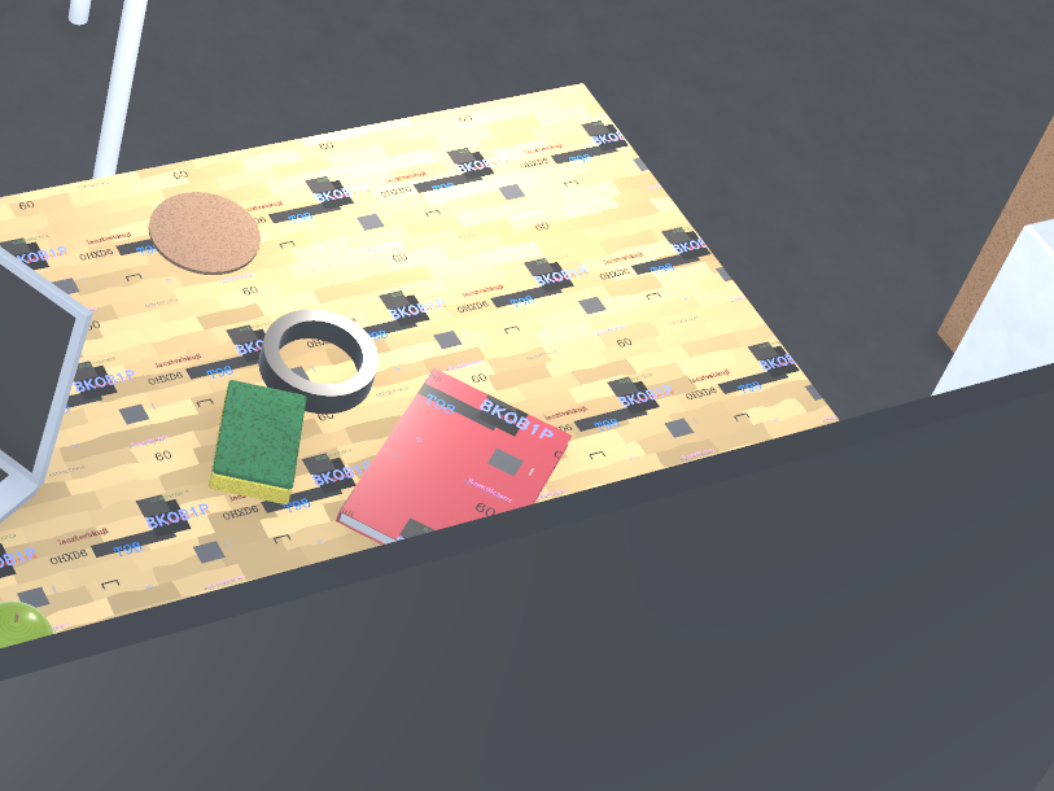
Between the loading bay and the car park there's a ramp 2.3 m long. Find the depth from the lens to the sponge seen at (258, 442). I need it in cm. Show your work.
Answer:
Actual size ≈ 7.0 cm
Opposite edges: (218, 434), (298, 449)
Size in the image = √((298 - 218)² + (449 - 434)²) = 81 px
Focal length ≈ 2560 px
Depth = focal length · actual size / size in the image = 2560 · 7.0 / 81 = 221.2 cm
